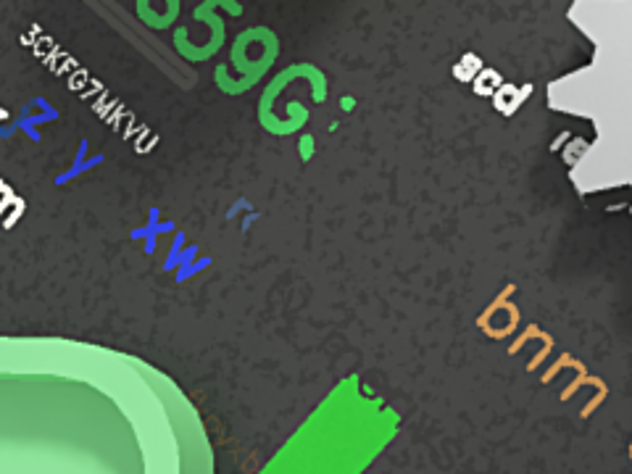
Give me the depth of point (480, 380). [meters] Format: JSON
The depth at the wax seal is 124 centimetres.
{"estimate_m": 0.169}
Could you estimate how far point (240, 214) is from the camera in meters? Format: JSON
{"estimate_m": 0.188}
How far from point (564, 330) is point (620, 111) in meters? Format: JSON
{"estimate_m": 0.031}
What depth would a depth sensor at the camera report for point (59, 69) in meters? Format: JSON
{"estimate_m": 0.205}
